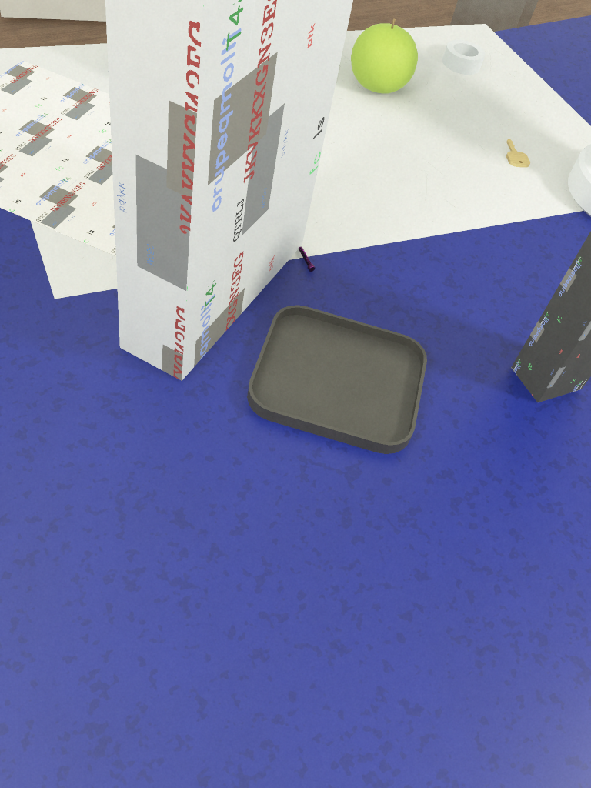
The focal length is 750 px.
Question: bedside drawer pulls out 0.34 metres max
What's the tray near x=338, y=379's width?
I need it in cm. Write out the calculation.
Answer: Depth ≈ 58.4 cm
Edges: (259, 355), (419, 402)
Span in pixels = sqrt((419 - 259)^2 + (402 - 355)^2) = 167 px
Actual span = depth * span in pixels / focal length = 58.4 * 167 / 750 = 13.0 cm
